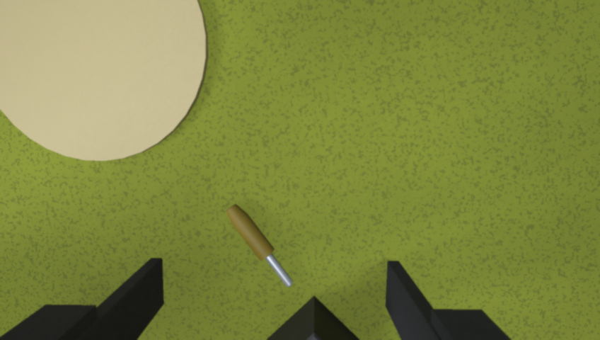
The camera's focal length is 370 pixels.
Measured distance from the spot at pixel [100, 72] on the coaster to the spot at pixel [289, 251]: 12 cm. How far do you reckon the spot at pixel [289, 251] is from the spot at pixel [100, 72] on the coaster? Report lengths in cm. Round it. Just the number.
12
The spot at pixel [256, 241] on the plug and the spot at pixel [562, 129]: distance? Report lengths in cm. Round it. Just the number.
15
